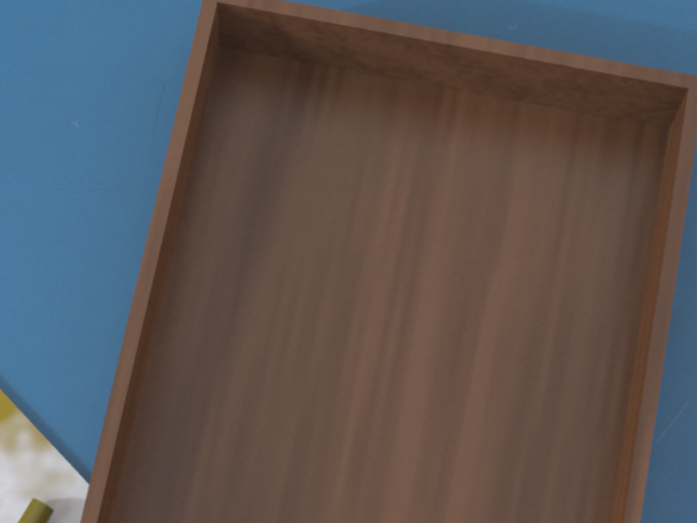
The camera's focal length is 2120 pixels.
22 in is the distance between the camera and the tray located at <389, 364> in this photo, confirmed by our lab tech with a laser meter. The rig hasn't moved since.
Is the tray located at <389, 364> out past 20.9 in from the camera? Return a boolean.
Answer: true
